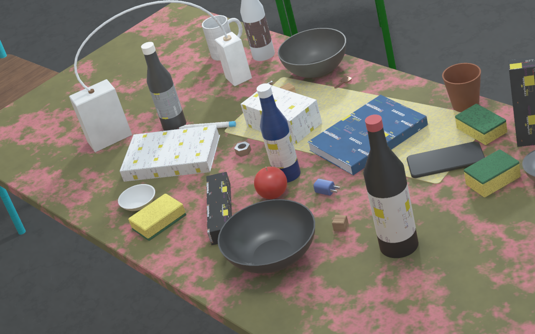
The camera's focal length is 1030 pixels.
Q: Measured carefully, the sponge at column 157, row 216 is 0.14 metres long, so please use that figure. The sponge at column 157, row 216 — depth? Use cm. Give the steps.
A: Physical span ≈ 14.0 cm, as given
Endpoints: (136, 231), (179, 202)
Apparent span = √((179 - 136)² + (231 - 202)²) = 52 px
Depth = focal length · physical span / apparent span = 1030 · 14.0 / 52 = 277.3 cm
